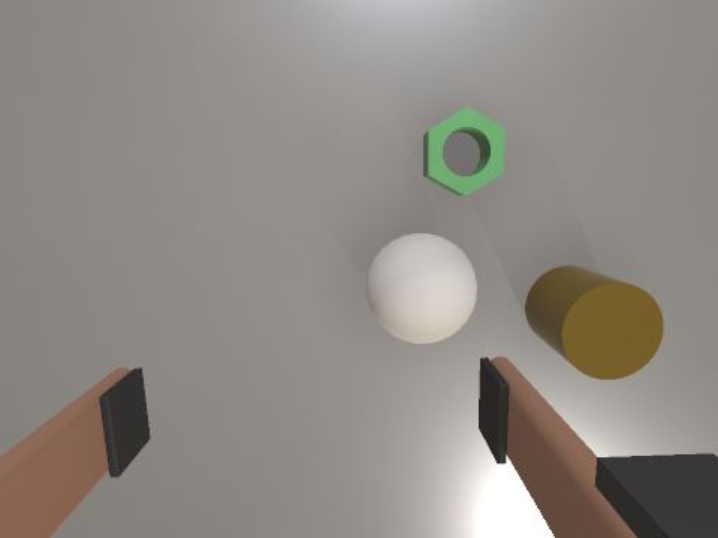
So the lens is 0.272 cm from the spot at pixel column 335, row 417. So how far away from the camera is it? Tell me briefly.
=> Roughly 0.272 m. The 0.272 cm figure must have the wrong number or unit.
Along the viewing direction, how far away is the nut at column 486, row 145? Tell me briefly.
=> Estimated at 0.228 m.
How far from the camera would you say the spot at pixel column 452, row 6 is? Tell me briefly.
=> The spot at pixel column 452, row 6 sits about 0.23 m away.
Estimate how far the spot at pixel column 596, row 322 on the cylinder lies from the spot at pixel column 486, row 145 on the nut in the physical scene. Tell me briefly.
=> Just about 0.103 m.
